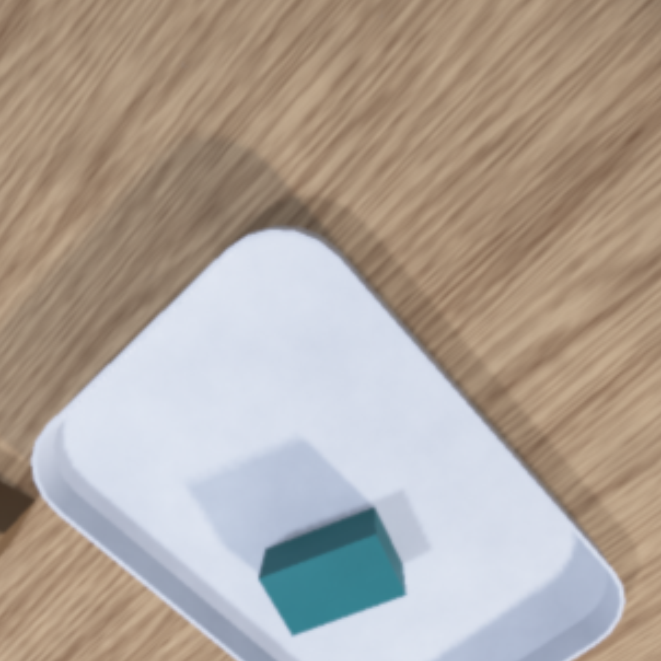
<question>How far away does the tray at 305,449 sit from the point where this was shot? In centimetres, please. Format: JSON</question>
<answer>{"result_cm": 34.6}</answer>
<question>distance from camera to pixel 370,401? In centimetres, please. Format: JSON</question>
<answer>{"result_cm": 33.7}</answer>
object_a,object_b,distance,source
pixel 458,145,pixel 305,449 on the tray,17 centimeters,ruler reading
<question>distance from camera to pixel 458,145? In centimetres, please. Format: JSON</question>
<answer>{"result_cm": 30.4}</answer>
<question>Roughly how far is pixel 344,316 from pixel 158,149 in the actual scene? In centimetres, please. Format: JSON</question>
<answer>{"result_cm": 11.5}</answer>
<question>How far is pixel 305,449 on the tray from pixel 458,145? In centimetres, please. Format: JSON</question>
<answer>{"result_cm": 17}</answer>
